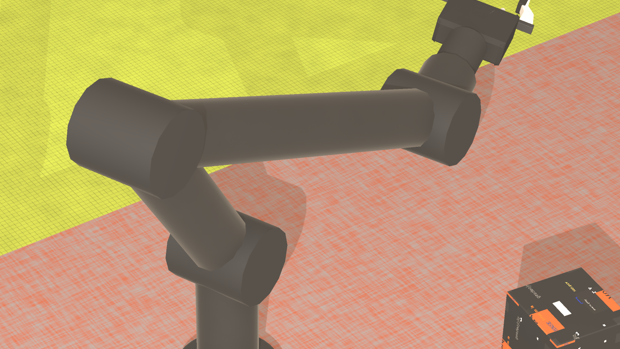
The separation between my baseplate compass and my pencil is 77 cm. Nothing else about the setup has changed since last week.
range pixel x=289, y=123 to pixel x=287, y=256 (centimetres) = 35
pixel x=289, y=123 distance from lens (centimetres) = 158
